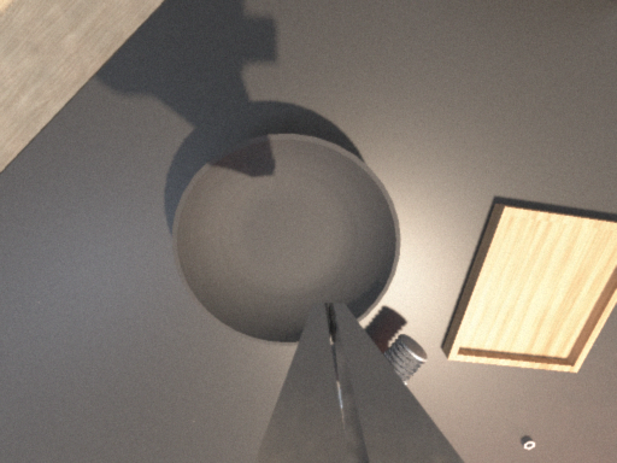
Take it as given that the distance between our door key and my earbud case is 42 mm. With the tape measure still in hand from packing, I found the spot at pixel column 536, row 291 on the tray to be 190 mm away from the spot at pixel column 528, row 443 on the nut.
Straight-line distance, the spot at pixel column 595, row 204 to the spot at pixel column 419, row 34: 197 mm.
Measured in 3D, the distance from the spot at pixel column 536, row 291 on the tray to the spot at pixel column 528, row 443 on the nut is 190 mm.
